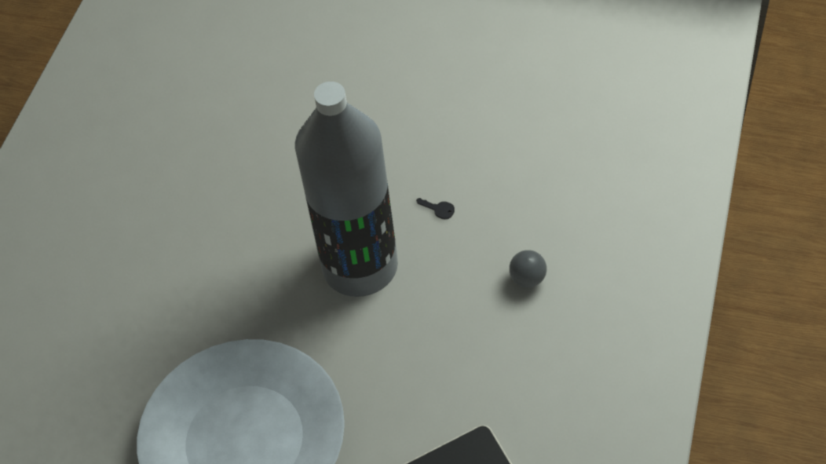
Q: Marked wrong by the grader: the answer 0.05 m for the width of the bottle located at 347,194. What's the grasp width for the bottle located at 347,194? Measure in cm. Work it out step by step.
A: Depth ≈ 141.0 cm
Opposite edges: (305, 197), (387, 179)
Size in the image = √((387 - 305)² + (197 - 179)²) = 84 px
Focal length ≈ 1360 px
Actual size = depth · size in the image / focal length = 141.0 · 84 / 1360 = 8.7 cm
